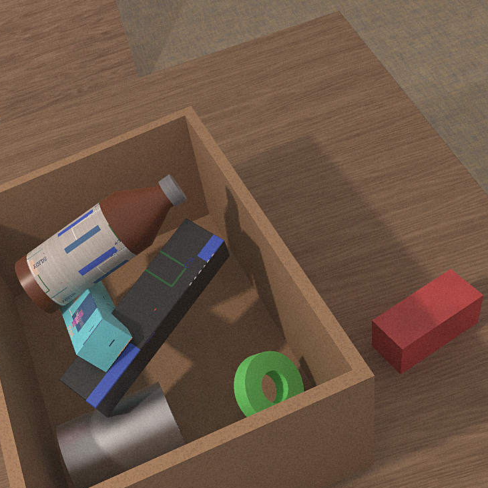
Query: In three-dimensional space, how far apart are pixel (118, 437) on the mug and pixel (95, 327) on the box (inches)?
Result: 4.3 inches
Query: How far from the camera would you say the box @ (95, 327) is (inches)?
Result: 25.5 inches
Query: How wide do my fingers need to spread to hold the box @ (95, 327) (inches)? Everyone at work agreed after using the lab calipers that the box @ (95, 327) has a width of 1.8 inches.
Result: 1.8 inches
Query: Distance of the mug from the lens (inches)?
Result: 25.1 inches
